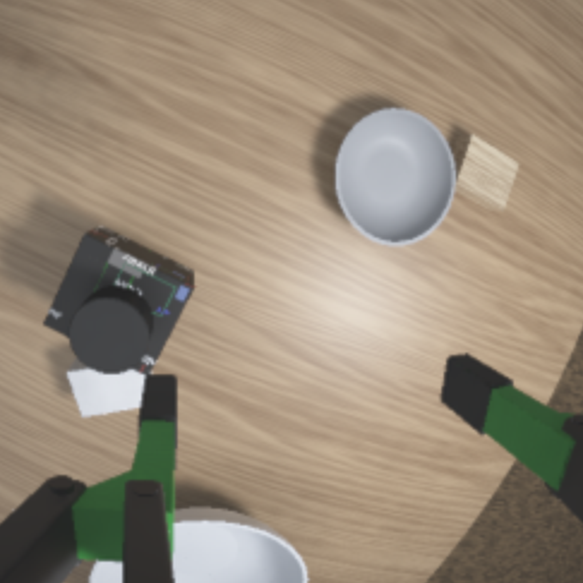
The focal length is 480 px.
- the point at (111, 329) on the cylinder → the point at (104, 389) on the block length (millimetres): 92
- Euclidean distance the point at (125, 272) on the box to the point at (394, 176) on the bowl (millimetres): 211
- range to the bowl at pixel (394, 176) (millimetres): 355
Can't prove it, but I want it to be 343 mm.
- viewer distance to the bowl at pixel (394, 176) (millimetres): 355
